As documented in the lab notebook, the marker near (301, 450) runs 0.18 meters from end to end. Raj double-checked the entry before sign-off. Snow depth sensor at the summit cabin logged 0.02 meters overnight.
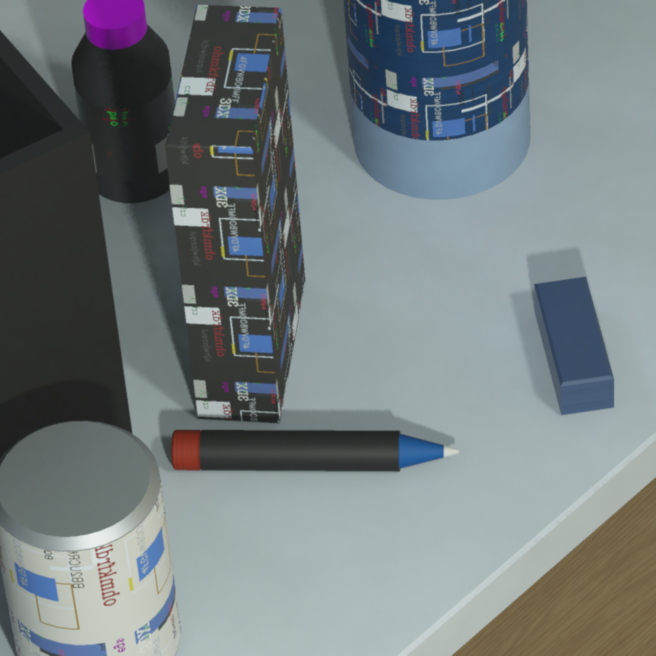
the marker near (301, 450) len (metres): 0.18
